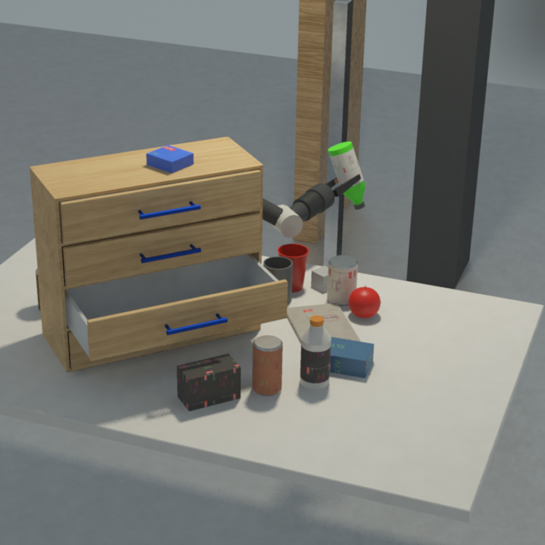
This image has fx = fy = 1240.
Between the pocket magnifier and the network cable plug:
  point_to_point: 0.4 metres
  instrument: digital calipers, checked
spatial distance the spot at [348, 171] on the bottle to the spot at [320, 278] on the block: 0.4 metres
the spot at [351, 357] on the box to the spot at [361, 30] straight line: 2.8 metres
